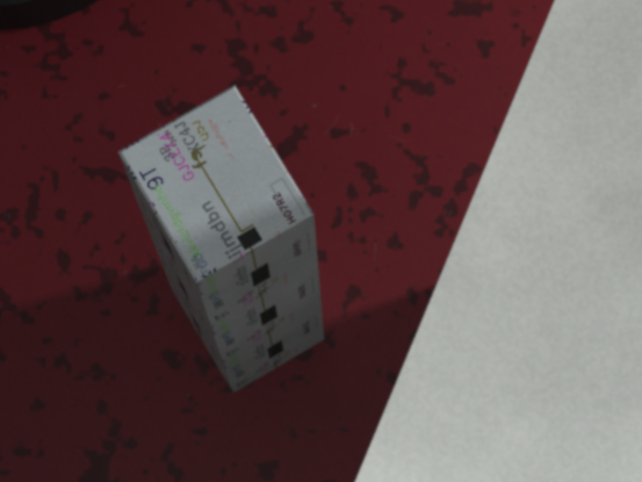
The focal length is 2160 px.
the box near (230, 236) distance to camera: 24.7 in
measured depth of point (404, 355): 31.9 in
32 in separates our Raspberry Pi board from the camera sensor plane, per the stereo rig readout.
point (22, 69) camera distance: 33.1 in
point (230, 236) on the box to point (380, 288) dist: 7.8 in
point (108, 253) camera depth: 32.4 in
